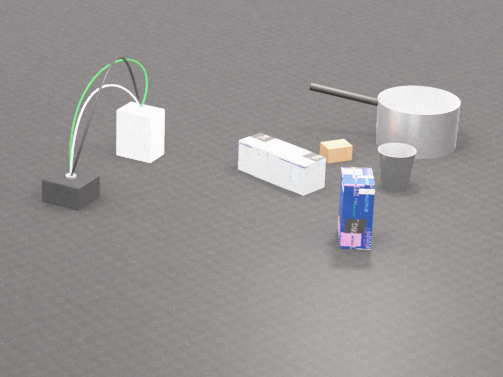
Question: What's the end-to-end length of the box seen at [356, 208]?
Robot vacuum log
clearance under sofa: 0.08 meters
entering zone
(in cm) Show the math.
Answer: Distance ≈ 364.3 cm
Edges: (353, 248), (358, 167)
Span in the image = √((358 − 353)² + (248 − 167)²) = 81 px
Focal length ≈ 1710 px
Real span = distance × span in the image / focal length = 364.3 × 81 / 1710 = 17.3 cm
